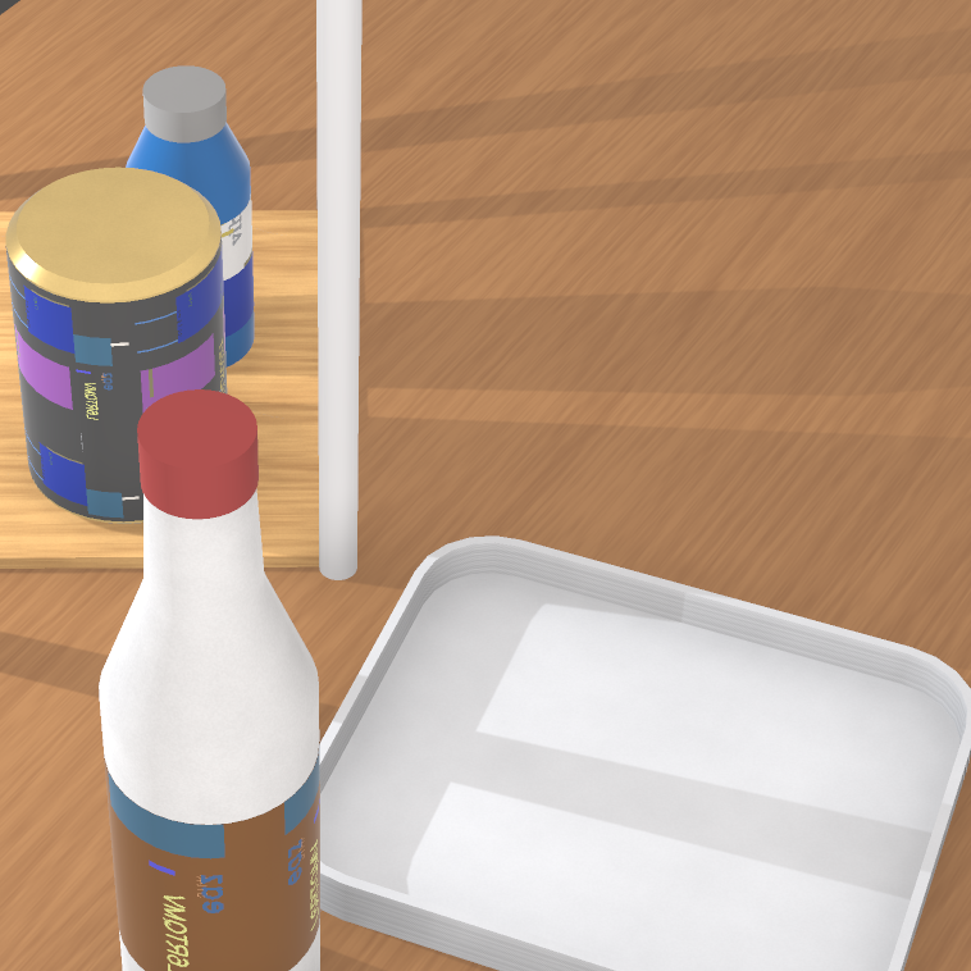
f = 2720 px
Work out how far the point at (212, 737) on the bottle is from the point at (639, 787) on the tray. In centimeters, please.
Around 22.3 centimetres
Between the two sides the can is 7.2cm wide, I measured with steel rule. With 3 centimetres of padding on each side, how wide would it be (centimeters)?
13.2 centimetres
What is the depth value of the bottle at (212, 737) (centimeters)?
Around 71.2 centimetres
